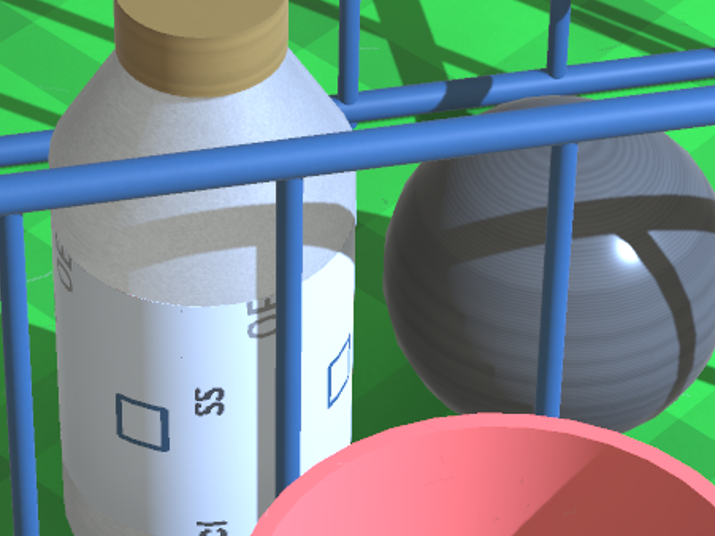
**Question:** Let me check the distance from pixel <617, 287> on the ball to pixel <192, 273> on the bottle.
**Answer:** 8.6 cm.

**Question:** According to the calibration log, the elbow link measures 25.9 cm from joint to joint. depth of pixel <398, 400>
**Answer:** 77.3 cm.

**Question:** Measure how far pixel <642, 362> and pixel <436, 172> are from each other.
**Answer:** 5.3 cm.

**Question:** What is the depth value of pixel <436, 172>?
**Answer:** 73.7 cm.

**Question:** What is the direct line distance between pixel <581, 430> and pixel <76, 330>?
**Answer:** 12.6 cm.

